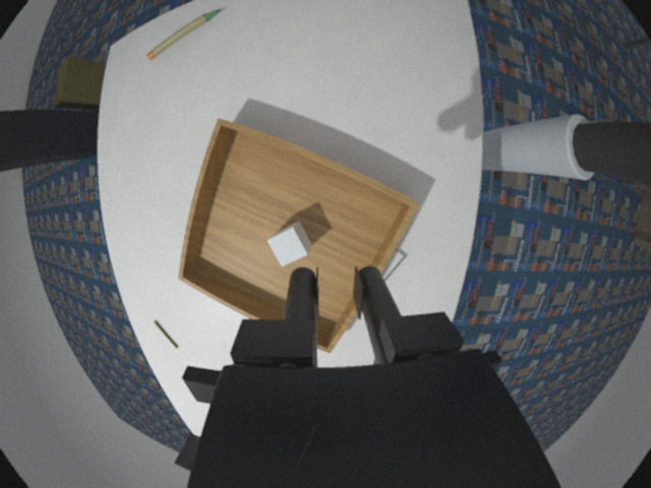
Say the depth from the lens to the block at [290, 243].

22.9 centimeters.

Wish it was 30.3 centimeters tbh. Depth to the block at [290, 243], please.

22.9 centimeters.

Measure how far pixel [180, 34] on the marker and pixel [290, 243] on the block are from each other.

31.7 centimeters.

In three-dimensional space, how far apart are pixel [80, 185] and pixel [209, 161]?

209.4 centimeters.

